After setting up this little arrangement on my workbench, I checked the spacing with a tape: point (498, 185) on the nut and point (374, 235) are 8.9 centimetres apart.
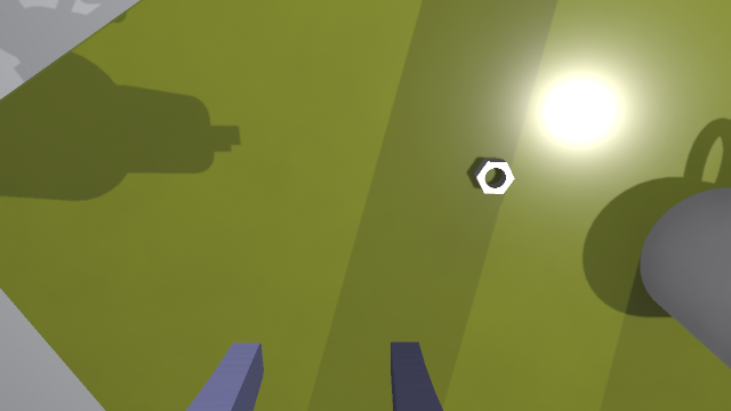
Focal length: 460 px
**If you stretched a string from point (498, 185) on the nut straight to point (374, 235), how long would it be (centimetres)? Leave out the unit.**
8.9

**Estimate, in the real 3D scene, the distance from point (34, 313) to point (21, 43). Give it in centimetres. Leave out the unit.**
123.1

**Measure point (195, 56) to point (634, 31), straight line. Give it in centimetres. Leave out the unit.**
26.5

